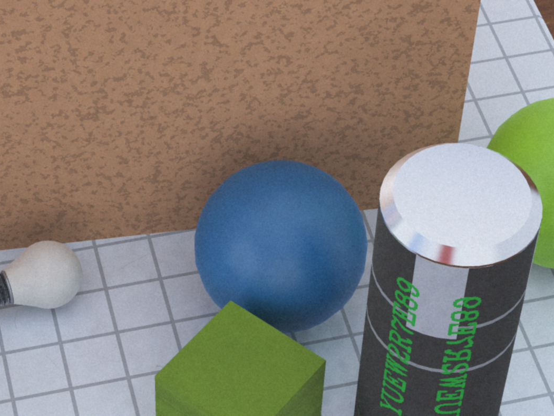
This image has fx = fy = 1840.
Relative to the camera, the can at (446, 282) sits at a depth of 0.586 m.
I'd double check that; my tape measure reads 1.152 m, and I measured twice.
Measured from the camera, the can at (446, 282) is 1.152 m away.
